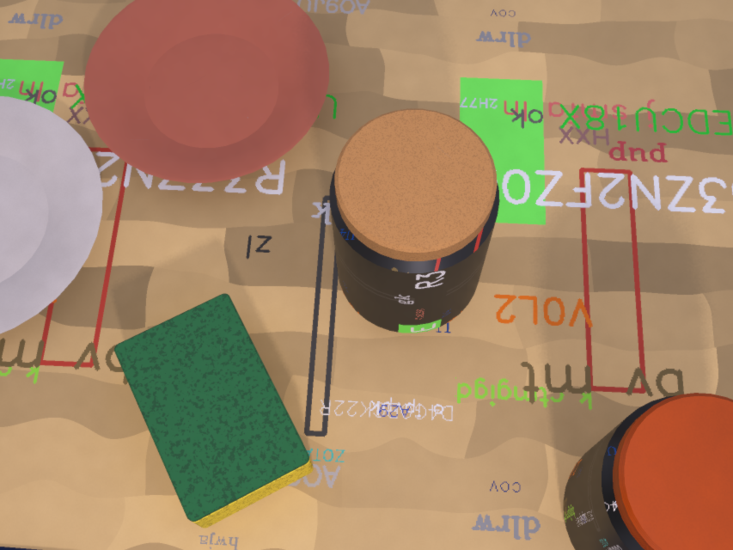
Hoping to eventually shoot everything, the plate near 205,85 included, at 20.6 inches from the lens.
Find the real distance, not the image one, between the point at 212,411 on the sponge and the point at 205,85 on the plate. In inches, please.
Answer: 9.4 inches.
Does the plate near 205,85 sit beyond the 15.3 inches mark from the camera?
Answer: Yes.
